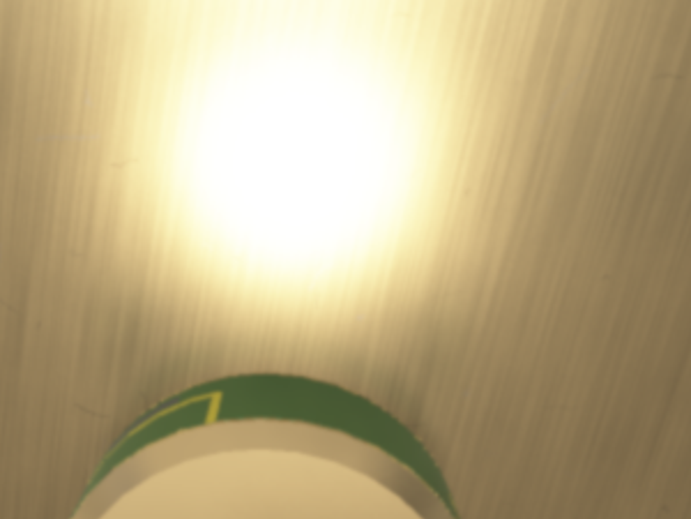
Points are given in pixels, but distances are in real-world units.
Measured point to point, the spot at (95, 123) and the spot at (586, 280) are 103 mm apart.
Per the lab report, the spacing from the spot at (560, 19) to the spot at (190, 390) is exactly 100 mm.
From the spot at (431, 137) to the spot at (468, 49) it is 17 mm.
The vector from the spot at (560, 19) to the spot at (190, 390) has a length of 100 mm.
